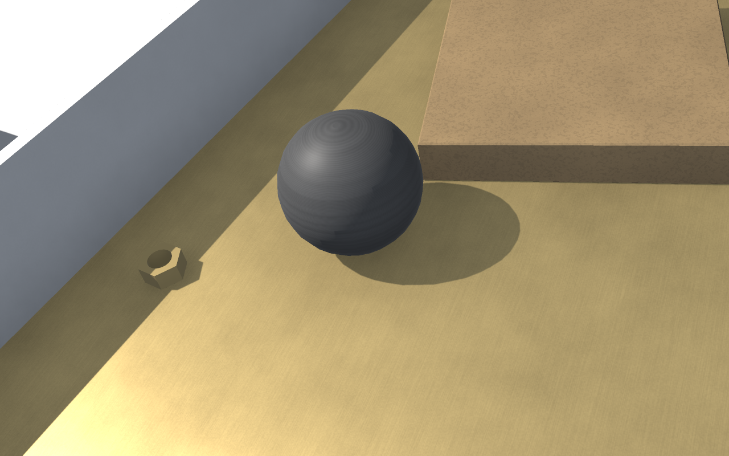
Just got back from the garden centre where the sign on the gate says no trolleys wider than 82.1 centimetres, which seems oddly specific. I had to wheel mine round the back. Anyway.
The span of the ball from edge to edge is 6.4 centimetres.
